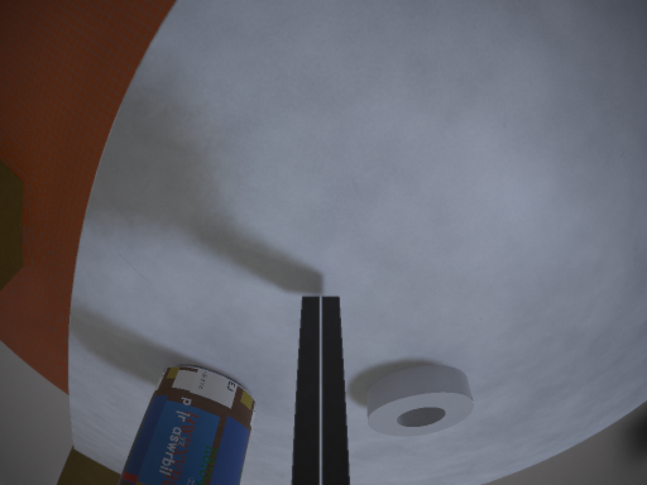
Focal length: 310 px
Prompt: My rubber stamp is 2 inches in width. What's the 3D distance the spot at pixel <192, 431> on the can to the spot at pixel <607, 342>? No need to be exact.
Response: approximately 11 inches

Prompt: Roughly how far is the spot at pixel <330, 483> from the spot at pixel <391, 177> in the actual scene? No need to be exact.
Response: approximately 4 inches

